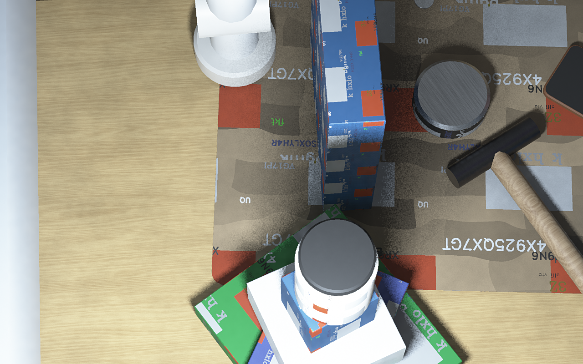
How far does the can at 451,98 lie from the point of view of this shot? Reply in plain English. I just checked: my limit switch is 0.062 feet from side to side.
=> The depth is 5.8 feet.
